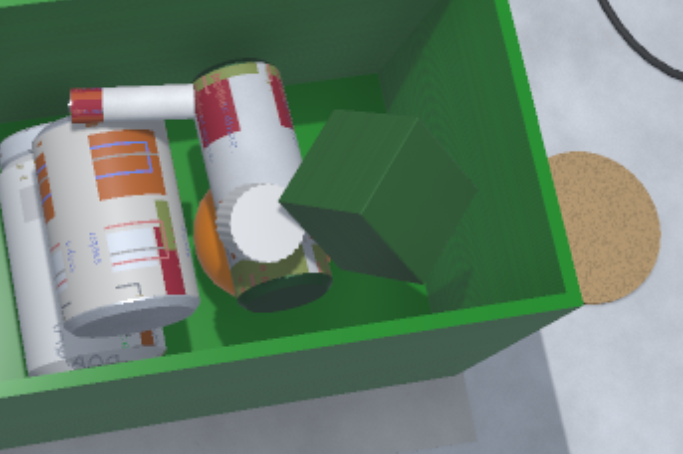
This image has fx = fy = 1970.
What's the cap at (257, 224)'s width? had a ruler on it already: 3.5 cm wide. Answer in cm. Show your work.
Actual size = 3.5 cm (from the question)
Answer: 3.5 cm
